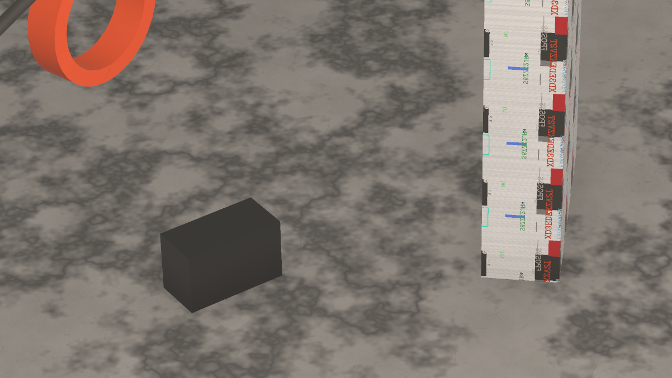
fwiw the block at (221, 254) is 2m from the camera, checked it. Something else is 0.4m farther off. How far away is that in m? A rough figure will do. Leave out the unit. 2.4
